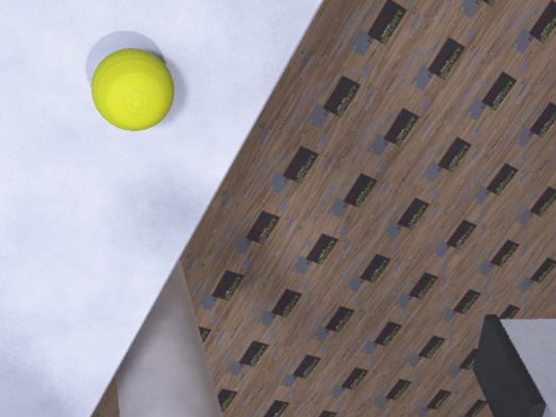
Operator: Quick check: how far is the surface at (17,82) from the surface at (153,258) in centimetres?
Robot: 12.9
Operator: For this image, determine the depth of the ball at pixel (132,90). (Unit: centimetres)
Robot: 26.8
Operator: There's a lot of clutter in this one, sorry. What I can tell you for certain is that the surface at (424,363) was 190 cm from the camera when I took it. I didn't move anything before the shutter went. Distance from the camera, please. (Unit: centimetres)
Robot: 190
